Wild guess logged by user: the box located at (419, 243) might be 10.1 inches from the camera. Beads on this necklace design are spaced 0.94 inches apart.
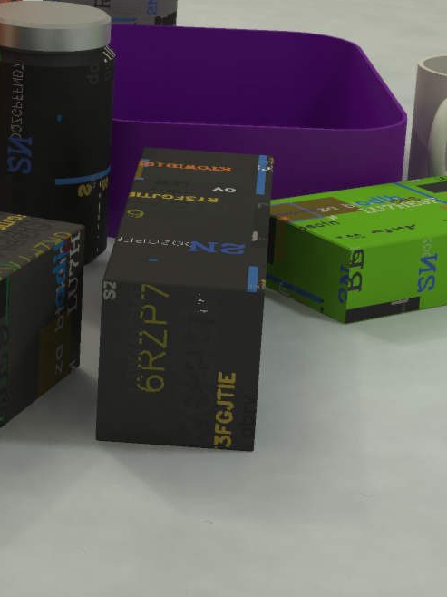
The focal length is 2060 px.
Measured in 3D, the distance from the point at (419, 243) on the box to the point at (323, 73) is 14.1 inches.
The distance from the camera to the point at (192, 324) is 32.3 inches.
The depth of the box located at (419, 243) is 39.6 inches.
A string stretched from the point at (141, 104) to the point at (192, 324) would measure 21.5 inches.
